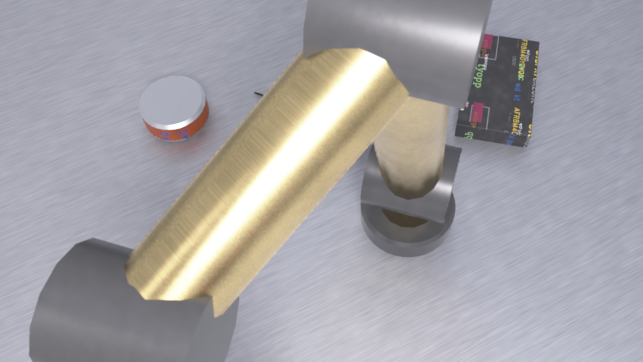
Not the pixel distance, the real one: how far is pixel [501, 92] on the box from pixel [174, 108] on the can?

Roughly 41.9 cm.

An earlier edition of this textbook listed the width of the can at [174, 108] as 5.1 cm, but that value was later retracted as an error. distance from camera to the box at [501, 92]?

Roughly 92.2 cm.

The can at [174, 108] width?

Roughly 8.3 cm.

